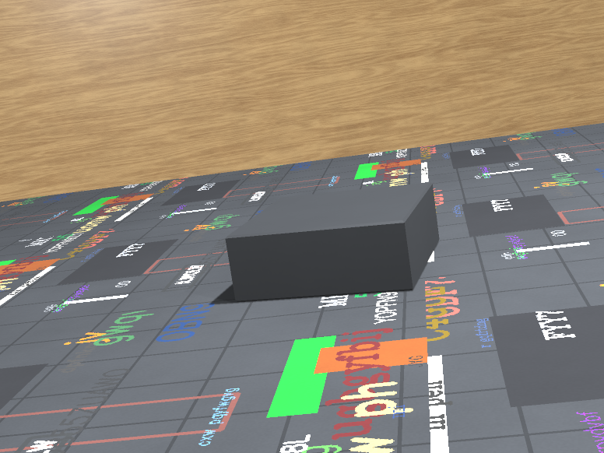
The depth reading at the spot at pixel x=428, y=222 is 0.39 metres.
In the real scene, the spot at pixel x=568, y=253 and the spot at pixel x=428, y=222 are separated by 0.056 metres, point to point.
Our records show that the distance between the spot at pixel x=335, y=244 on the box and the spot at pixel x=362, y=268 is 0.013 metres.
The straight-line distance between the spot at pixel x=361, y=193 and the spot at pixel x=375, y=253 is 0.064 metres.
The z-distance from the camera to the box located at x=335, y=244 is 0.346 metres.
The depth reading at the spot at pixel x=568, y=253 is 0.361 metres.
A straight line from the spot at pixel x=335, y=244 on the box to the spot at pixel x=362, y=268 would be 0.013 metres long.
